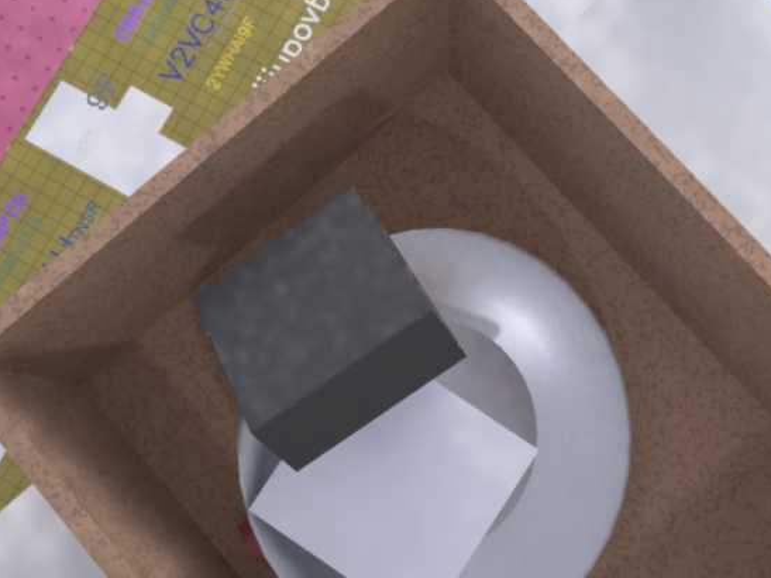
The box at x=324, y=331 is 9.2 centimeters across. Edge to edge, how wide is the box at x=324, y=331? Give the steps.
Actual span ≈ 9.2 cm (as stated)
So the width is 9.2 cm.
